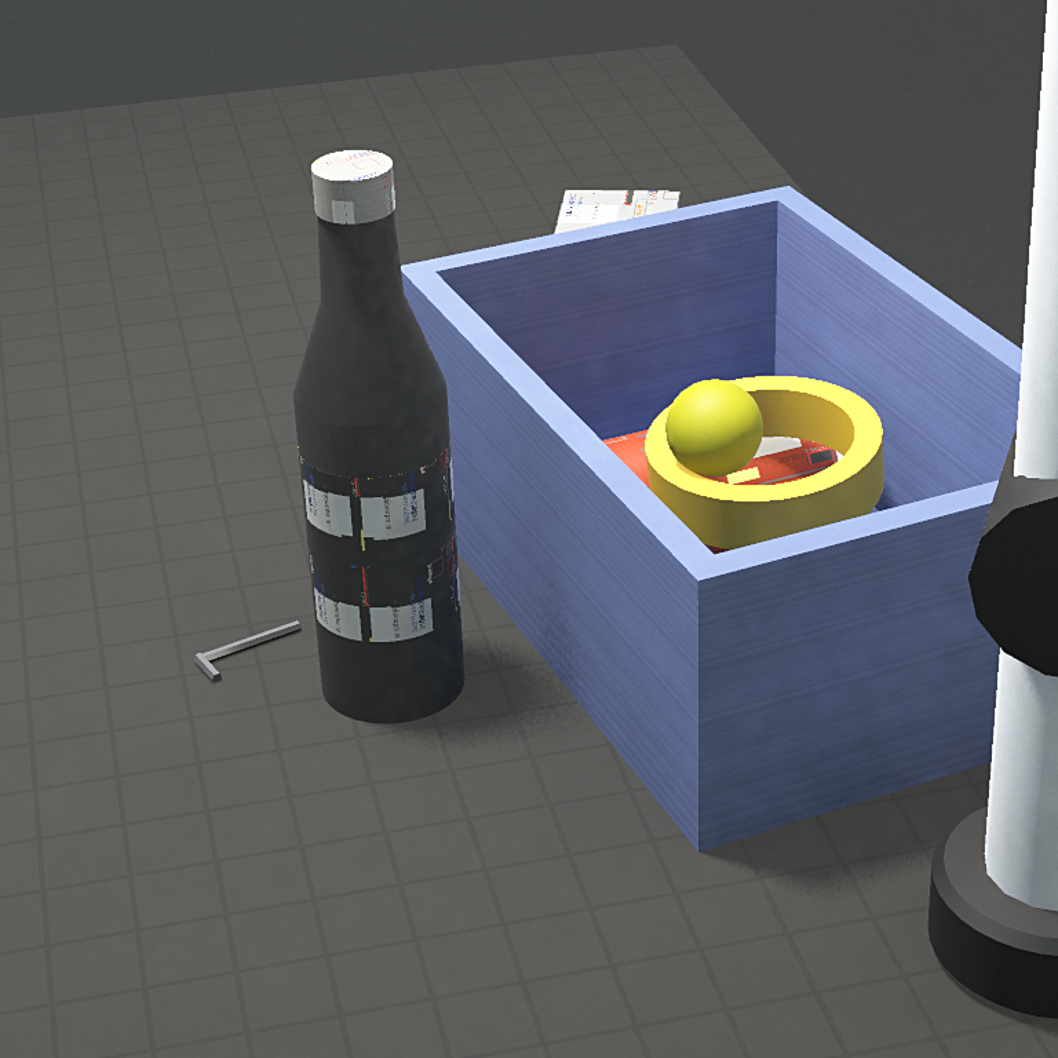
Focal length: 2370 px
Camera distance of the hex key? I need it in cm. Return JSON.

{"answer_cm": 101.5}

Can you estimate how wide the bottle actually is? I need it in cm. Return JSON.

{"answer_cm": 5.9}

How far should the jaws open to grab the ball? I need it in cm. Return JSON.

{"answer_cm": 3.9}

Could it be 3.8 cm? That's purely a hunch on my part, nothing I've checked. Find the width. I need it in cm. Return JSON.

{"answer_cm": 3.9}

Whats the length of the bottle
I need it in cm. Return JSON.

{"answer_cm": 23.5}

